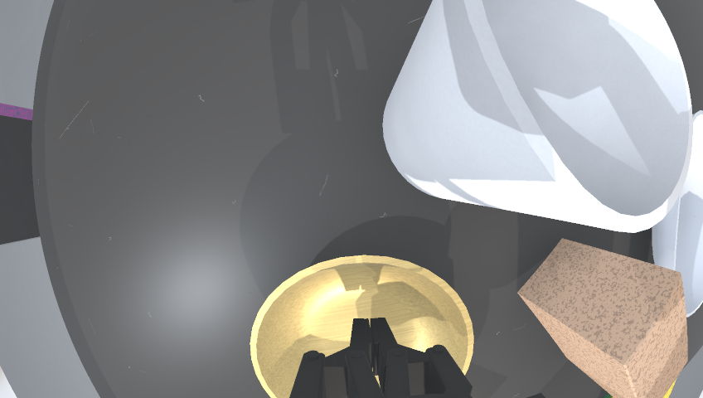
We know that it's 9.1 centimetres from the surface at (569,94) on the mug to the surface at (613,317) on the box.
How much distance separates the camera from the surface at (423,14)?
approx. 13.2 centimetres

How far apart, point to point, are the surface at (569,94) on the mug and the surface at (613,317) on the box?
9.1 centimetres

